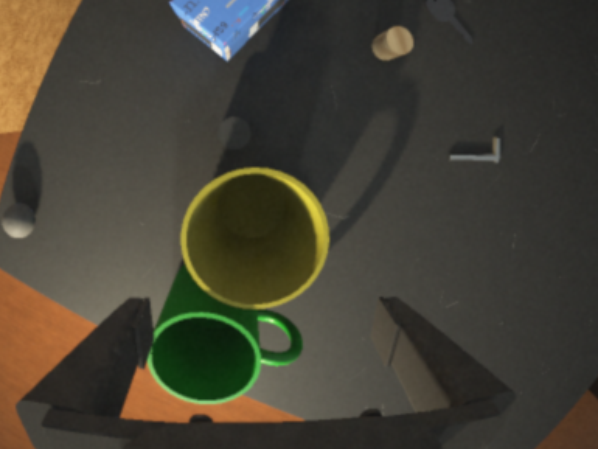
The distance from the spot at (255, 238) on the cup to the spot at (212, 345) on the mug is 4 inches.
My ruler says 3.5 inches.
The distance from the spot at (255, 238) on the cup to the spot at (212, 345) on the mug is 3.5 inches.
